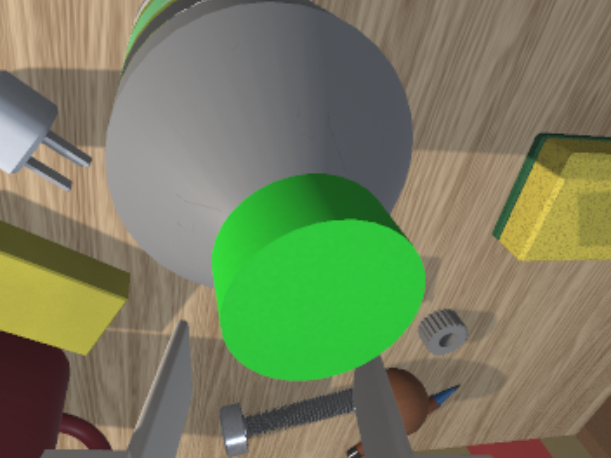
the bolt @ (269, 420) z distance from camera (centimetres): 28.5
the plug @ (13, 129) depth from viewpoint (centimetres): 14.7
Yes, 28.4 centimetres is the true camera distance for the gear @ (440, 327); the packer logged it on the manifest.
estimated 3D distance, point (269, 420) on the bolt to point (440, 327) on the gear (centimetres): 11.9
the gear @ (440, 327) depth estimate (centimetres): 28.4
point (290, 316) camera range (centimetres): 6.4
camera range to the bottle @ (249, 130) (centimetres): 7.3
